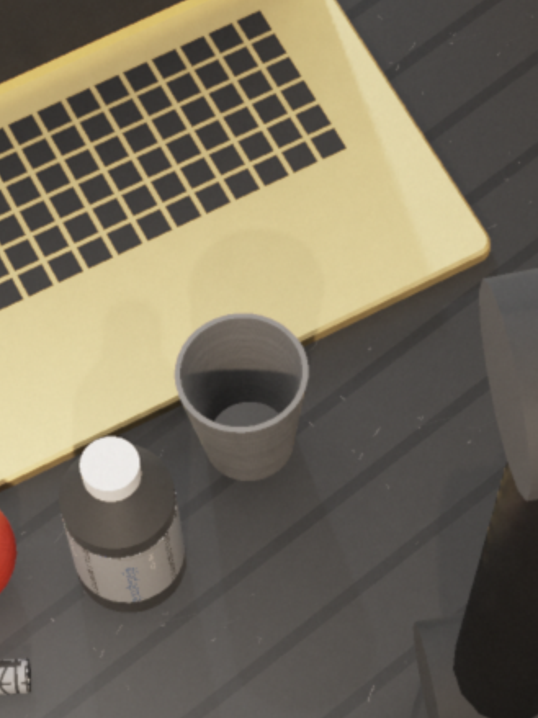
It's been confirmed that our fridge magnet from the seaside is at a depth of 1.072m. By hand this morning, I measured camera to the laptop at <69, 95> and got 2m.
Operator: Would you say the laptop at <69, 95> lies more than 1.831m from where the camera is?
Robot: yes
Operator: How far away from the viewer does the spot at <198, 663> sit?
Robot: The distance from the camera to the spot at <198, 663> is 1.812m.
